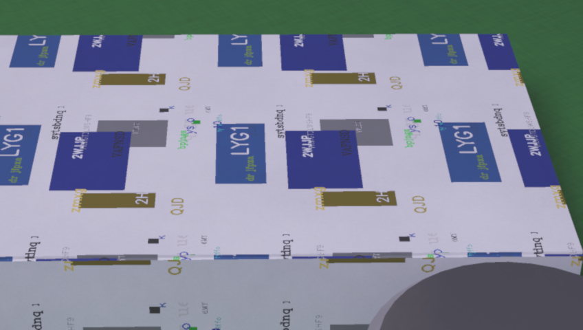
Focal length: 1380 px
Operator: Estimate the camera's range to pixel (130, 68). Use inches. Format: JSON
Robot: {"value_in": 19.2}
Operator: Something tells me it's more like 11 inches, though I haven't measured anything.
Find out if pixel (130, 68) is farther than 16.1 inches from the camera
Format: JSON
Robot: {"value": true}
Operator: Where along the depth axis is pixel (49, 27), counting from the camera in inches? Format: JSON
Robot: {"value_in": 22.9}
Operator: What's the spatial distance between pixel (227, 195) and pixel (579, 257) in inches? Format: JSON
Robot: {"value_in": 4.2}
